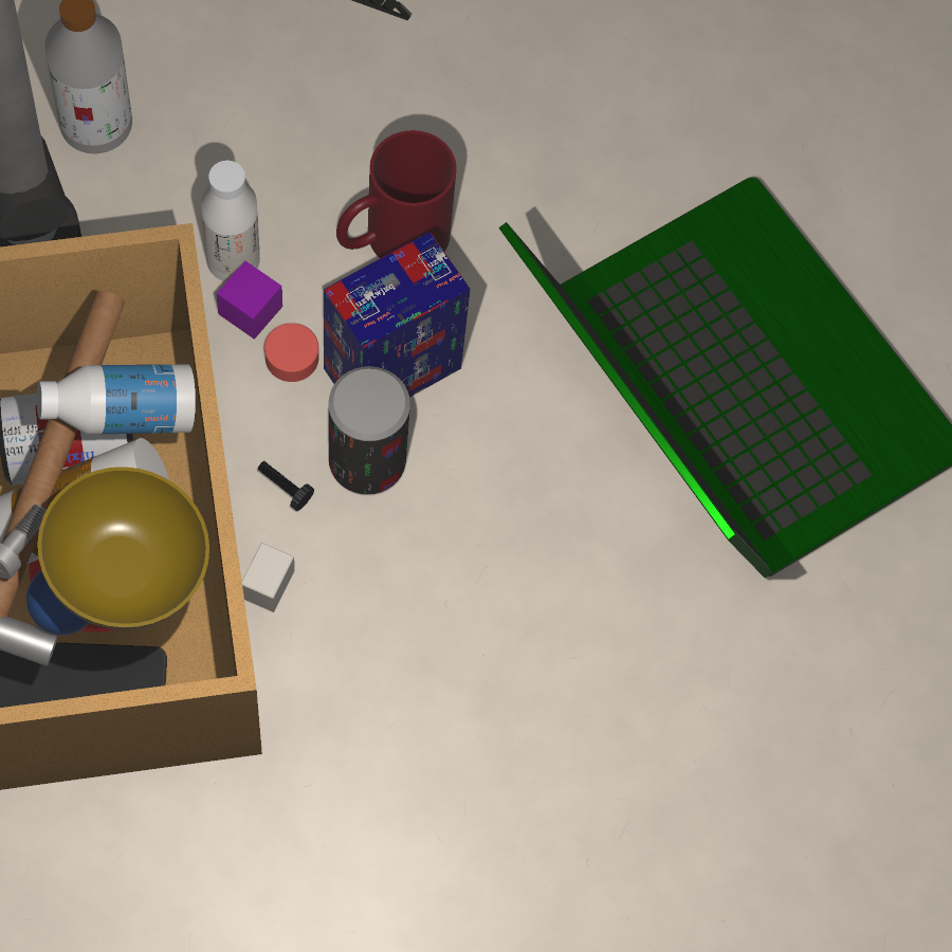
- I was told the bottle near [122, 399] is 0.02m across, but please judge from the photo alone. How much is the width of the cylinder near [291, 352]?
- Maybe 0.05m.
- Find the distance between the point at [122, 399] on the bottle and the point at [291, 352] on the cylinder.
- Estimated: 0.22m.
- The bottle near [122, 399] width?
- 0.05m or so.
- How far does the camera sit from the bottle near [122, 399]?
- Around 1.97m.
